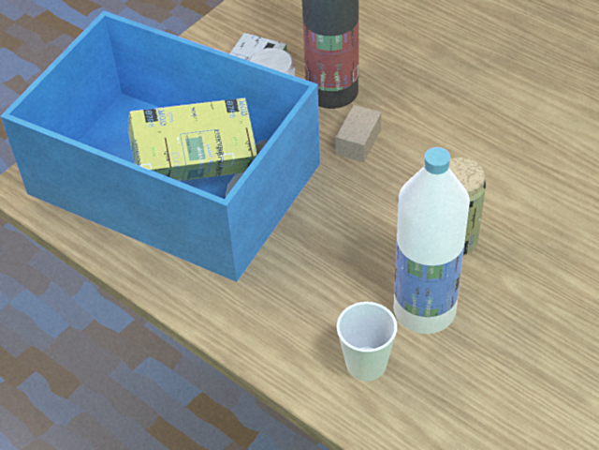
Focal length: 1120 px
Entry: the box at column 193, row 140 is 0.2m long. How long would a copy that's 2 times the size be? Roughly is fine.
0.4m
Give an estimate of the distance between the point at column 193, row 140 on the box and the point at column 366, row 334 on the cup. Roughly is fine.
0.4m
